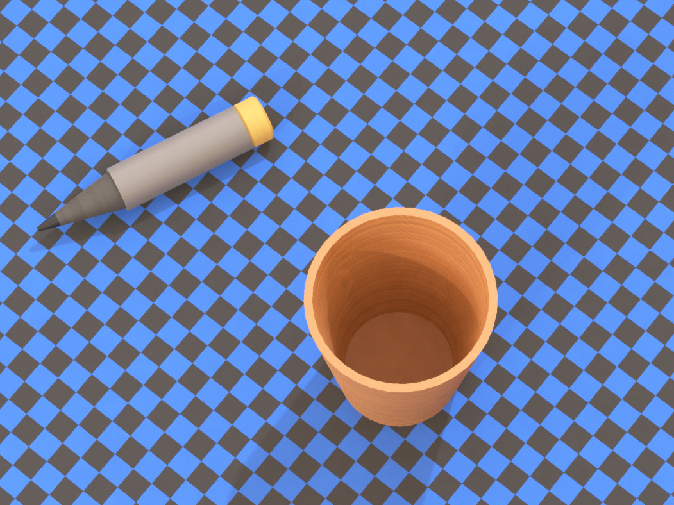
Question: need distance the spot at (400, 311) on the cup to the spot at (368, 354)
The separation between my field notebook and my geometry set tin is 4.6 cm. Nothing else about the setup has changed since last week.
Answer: 2.1 cm

